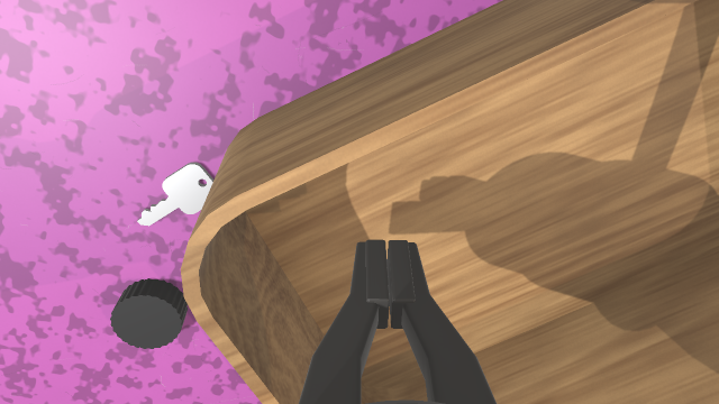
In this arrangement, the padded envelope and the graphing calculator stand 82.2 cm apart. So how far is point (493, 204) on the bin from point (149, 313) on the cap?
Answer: They're about 18.3 cm apart.
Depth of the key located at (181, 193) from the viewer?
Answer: It's 21.9 cm away.
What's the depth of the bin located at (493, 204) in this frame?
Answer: About 24.3 cm.
